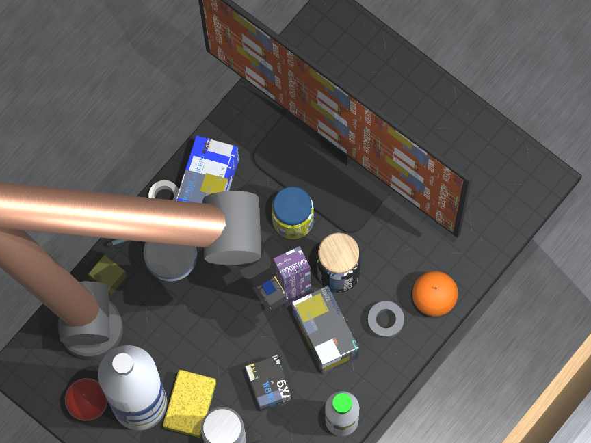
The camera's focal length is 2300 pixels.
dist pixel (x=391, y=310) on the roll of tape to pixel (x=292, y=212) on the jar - 0.2 metres
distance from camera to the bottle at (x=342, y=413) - 3.5 metres
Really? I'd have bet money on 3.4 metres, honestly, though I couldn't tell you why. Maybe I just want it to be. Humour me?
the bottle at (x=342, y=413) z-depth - 3.5 metres
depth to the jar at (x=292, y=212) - 3.7 metres
